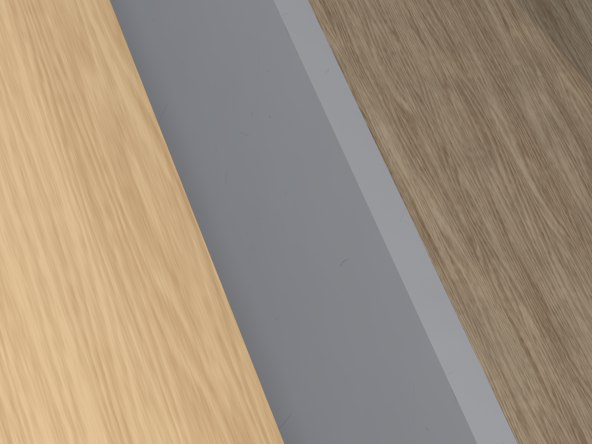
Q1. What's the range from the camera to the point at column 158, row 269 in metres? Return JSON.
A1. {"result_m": 1.118}

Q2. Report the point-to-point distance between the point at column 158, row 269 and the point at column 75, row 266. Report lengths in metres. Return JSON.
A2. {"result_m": 0.051}

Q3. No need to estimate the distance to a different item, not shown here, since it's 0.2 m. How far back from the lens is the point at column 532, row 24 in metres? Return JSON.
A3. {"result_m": 2.332}

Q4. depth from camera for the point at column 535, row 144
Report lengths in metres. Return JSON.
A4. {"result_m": 2.197}

